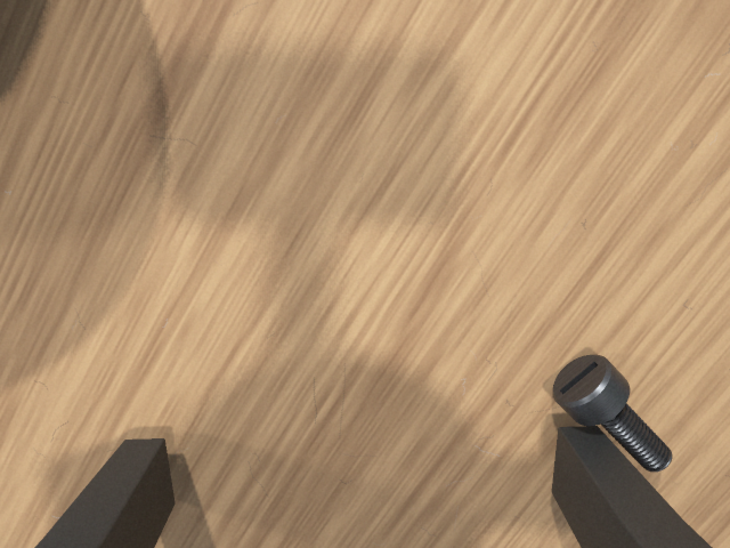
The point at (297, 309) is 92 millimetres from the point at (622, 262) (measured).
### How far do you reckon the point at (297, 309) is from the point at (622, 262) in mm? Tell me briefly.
From what you told me, 92 millimetres.

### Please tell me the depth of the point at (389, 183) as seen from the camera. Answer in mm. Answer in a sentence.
The camera is 133 millimetres from the point at (389, 183).

